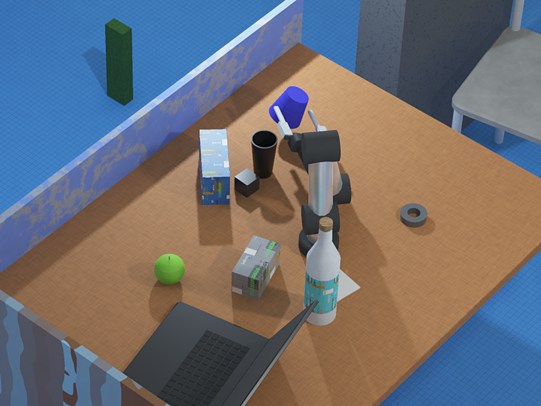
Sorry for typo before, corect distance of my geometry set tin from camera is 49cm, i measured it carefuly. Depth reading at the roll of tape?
507cm
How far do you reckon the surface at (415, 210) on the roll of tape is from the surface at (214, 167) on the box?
50cm
